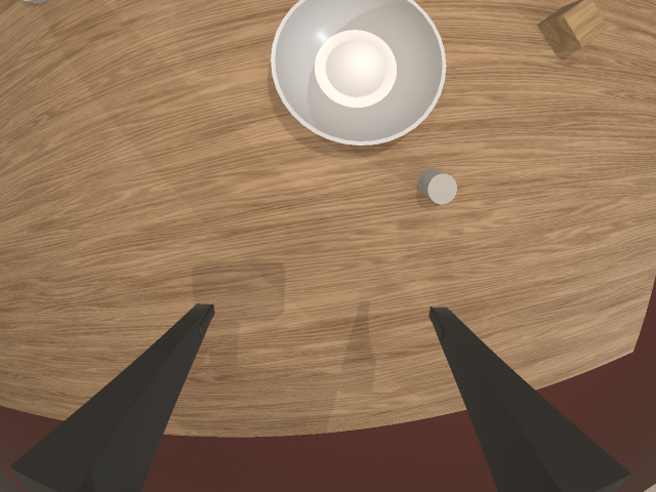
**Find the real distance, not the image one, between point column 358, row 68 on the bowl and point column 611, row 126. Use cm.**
28.4 centimetres

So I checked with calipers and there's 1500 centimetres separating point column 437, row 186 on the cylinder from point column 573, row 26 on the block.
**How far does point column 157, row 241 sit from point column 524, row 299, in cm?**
39.5 centimetres

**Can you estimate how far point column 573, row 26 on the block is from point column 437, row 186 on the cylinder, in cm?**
About 19.8 centimetres, going by the photo. Is 1500 centimetres a typo?

